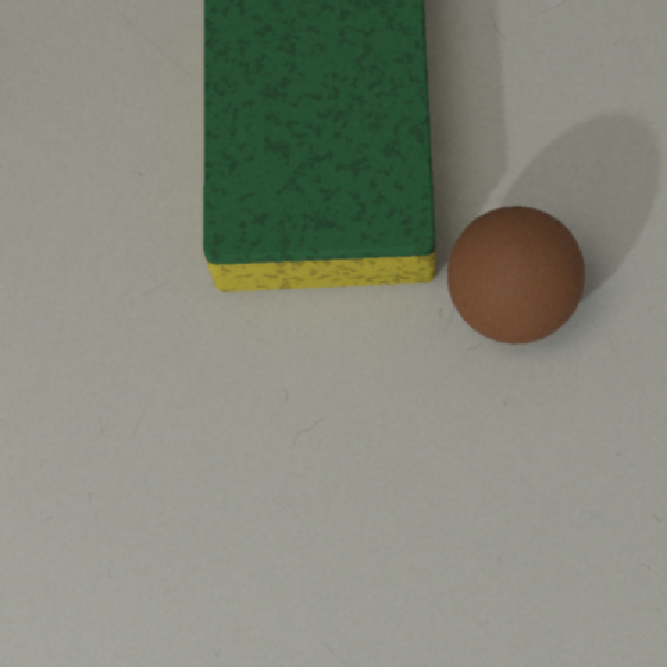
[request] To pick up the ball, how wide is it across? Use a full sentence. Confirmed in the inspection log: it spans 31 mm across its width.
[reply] The true width of the ball is 31 mm.
